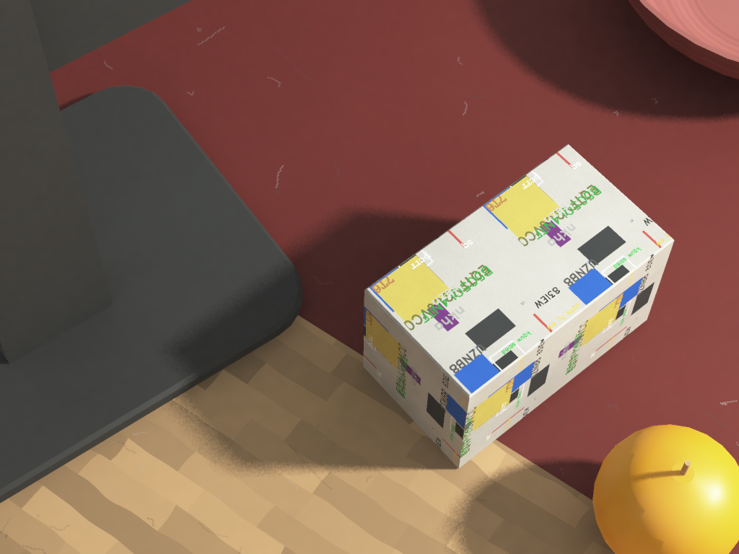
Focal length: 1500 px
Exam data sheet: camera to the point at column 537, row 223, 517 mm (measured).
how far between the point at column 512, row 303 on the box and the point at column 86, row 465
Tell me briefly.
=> Straight line: 161 mm.
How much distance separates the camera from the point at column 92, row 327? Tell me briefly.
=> Depth: 551 mm.
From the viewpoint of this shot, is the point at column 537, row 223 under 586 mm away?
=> yes
